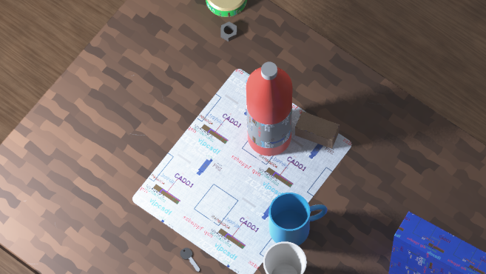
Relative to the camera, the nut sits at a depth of 430cm.
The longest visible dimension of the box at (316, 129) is 8cm.
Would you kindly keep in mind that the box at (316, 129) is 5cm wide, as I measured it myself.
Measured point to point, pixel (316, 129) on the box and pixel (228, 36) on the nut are 29cm apart.
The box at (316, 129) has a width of 5cm.
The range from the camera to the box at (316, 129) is 432cm.
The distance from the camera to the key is 425cm.
